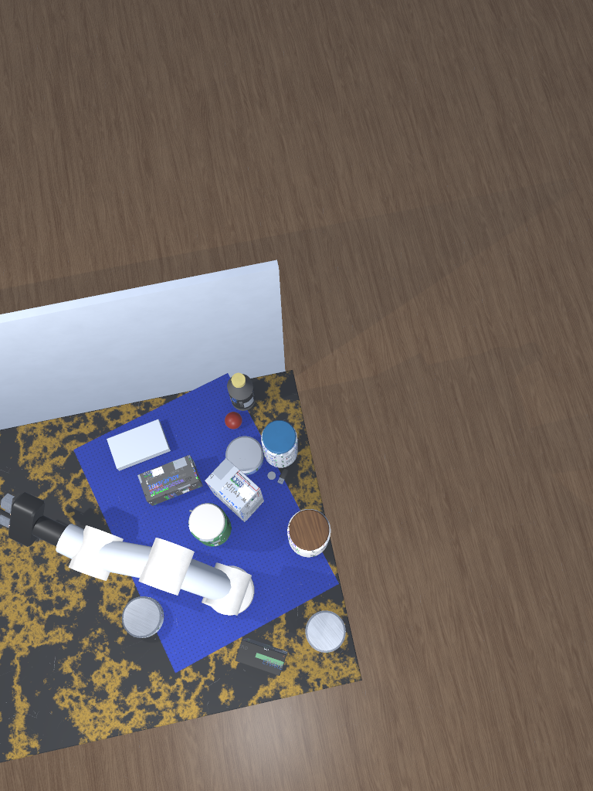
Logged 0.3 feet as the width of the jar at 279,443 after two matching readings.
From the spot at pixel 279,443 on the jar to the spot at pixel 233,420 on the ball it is 0.7 feet.
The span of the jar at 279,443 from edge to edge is 0.3 feet.
